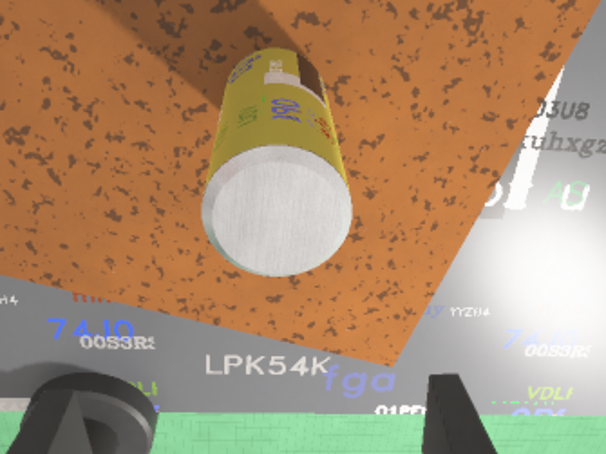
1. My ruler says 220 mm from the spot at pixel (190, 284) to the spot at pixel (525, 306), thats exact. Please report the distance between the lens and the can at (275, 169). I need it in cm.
19.8 cm
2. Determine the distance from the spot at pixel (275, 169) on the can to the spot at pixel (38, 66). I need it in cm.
17.6 cm
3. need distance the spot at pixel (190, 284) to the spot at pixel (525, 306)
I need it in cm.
22 cm
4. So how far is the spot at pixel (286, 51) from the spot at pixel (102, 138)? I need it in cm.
11 cm
